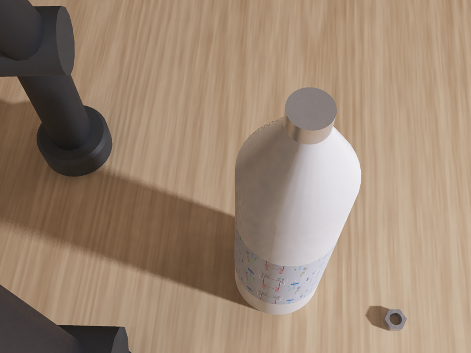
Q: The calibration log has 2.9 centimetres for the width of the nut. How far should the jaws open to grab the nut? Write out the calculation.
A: True size ≈ 2.9 cm (from the question)
No estimate is needed, so the answer is 2.9 cm.
